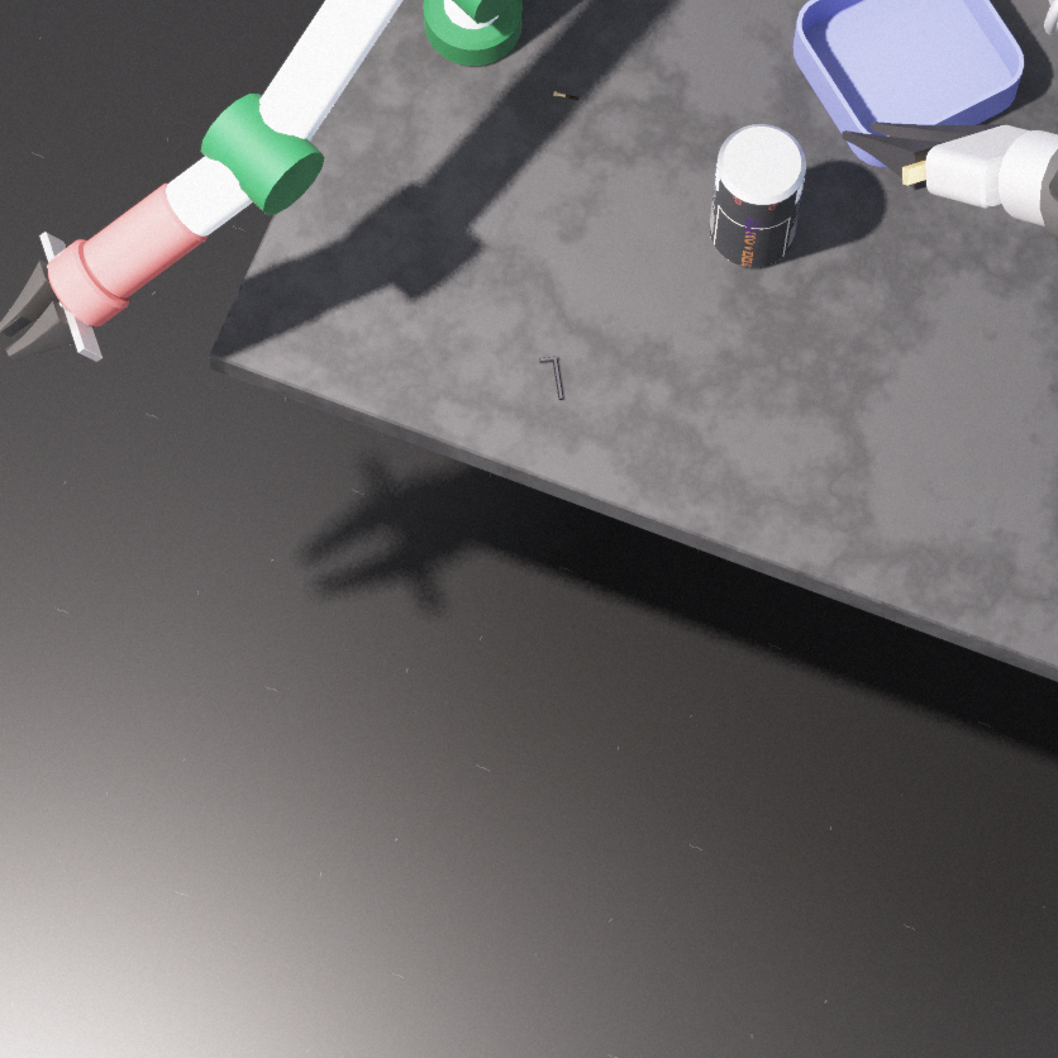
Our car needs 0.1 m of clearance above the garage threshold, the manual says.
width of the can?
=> about 0.06 m
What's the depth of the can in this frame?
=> about 2.96 m
